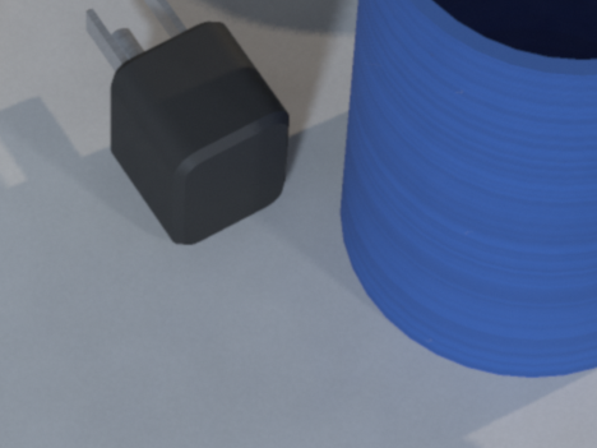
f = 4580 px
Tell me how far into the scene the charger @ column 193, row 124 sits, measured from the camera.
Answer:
About 827 millimeters.
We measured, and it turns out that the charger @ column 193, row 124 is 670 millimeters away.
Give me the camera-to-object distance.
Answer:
That's 670 millimeters.
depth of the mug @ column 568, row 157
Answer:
The depth is 625 millimeters.
